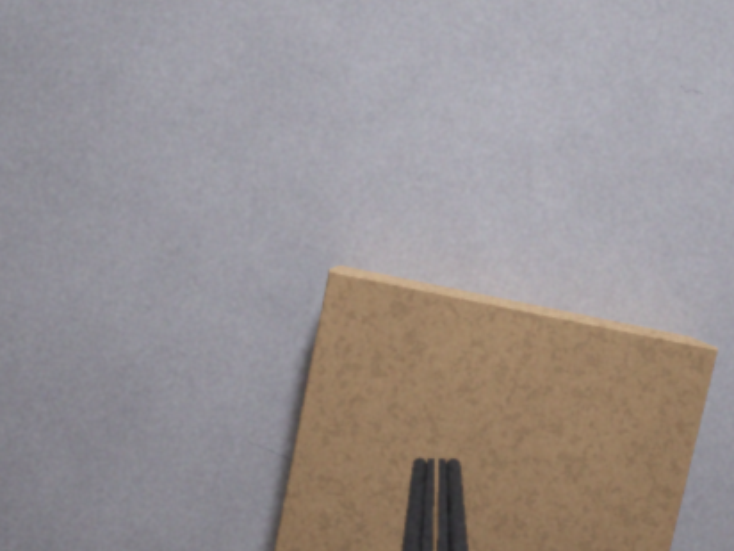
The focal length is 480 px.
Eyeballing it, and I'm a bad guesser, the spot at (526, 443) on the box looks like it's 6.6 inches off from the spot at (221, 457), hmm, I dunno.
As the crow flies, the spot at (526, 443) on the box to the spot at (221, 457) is 5.1 inches.
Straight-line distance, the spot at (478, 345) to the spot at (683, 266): 3.8 inches.
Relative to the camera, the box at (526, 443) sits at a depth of 7.2 inches.
